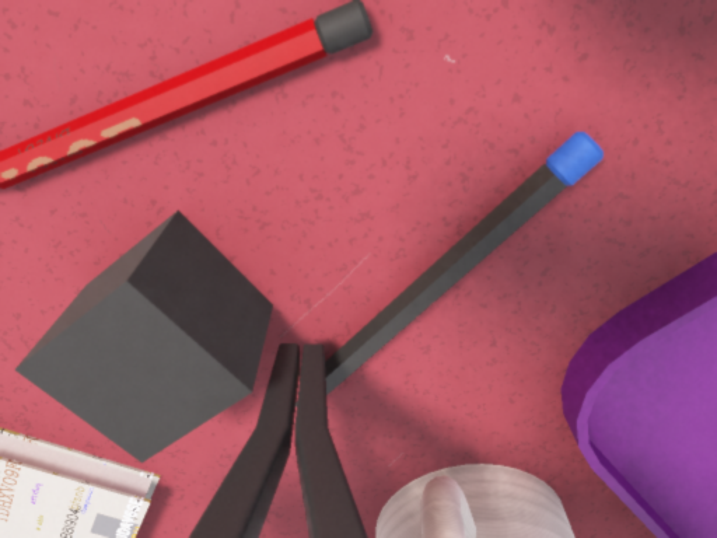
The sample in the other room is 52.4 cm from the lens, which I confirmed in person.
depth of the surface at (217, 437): 17.2 cm.
